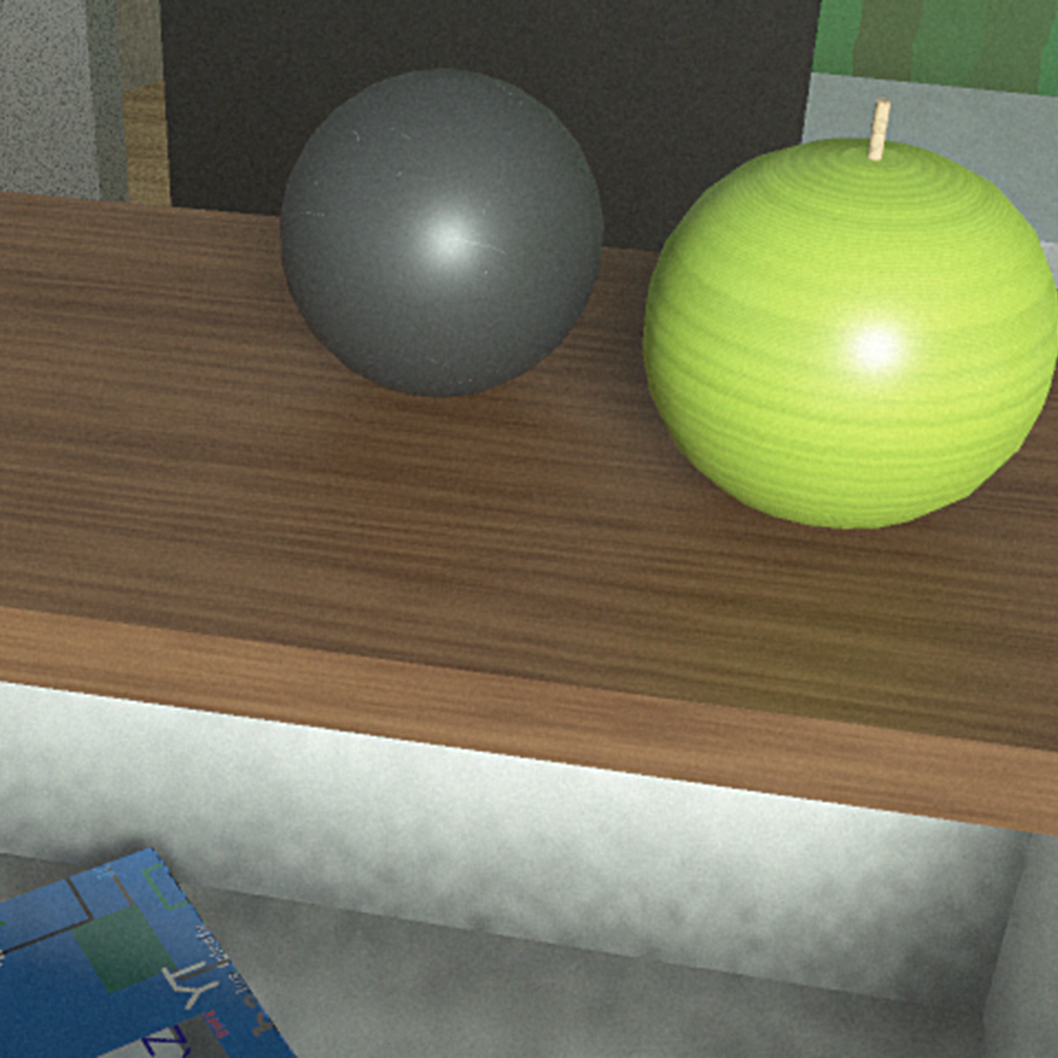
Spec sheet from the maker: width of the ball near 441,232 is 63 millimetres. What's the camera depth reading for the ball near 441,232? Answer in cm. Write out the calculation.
Physical span = 6.3 cm (as stated)
Edge pixels: (281, 232), (602, 232)
Apparent span = 602 − 281 = 321 px
Focal length ≈ 1790 px
Distance = focal length × physical span / apparent span = 1790 × 6.3 / 321 = 35.1 cm
